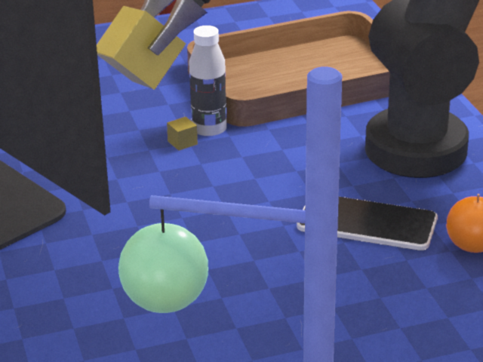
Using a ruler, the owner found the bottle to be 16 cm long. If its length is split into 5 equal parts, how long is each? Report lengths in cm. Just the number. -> 3.2
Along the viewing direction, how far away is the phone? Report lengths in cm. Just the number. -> 164.9
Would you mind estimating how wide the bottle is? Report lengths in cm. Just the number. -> 5
